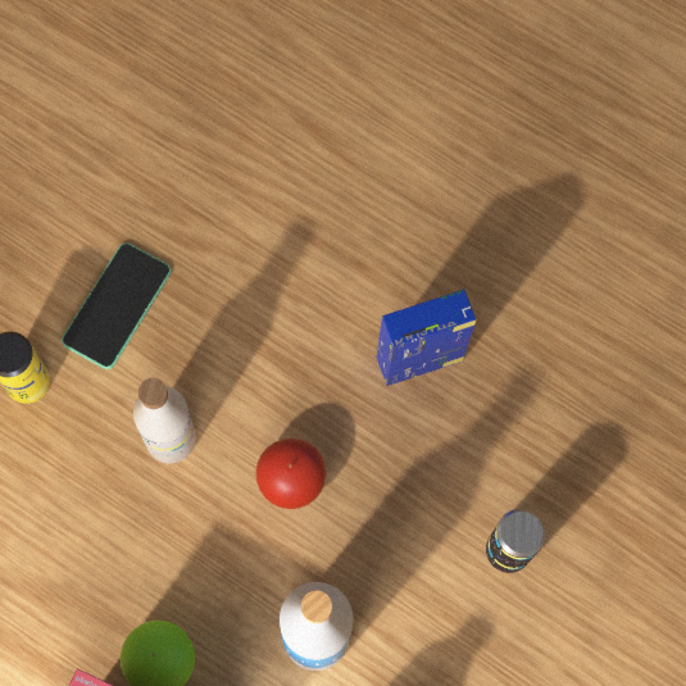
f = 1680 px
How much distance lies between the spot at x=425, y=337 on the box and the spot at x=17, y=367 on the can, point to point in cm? 45 centimeters
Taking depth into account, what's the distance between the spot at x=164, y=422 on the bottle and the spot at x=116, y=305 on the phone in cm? 25 centimeters
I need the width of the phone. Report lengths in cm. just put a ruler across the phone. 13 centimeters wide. 13 centimeters
